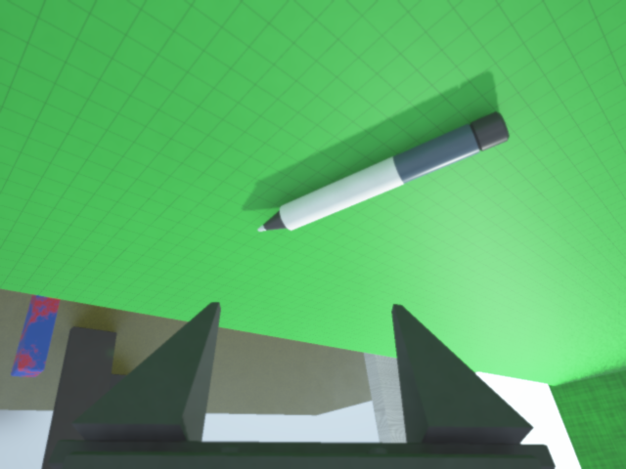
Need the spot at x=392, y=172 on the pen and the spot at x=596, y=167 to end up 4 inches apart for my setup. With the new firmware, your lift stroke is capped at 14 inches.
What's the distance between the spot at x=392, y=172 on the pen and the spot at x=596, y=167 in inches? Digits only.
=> 3.7
